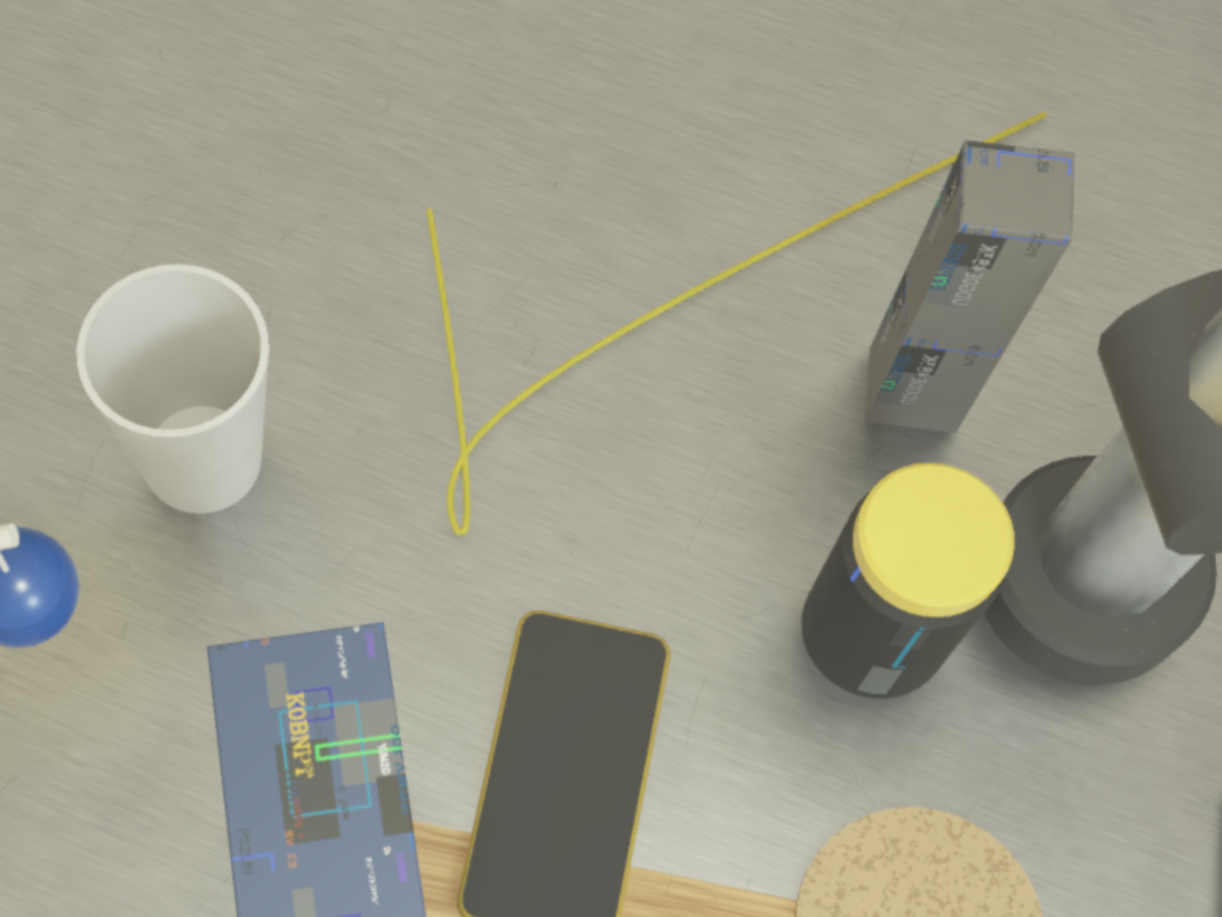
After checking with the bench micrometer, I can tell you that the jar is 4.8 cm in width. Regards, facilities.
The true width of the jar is 4.8 cm.
